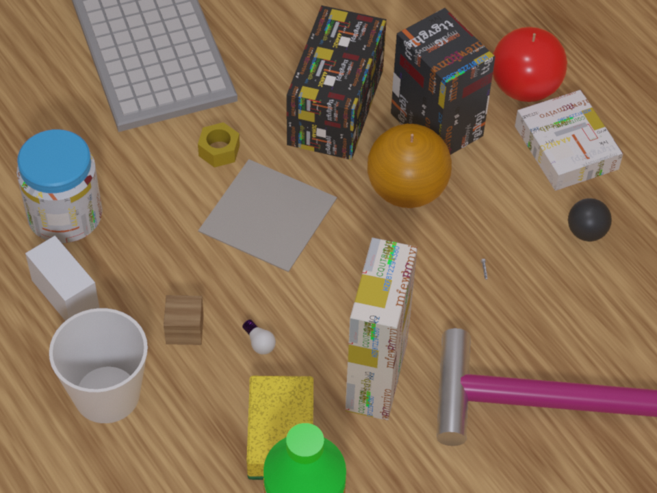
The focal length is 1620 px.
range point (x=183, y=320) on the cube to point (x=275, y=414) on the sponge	13 cm
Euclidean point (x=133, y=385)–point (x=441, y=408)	28 cm
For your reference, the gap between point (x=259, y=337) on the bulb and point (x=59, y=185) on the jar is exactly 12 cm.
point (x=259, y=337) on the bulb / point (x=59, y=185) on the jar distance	12 cm
